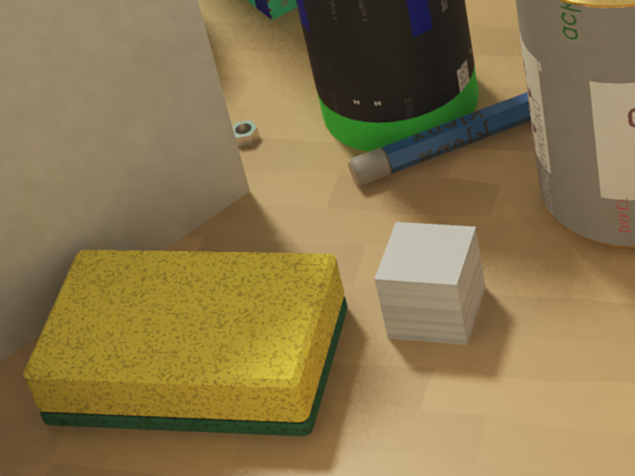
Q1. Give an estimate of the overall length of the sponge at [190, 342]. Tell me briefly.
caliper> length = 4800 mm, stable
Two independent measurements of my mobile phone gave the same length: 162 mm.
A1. It looks closer to 100 mm, so I'd double-check that 4800 mm.

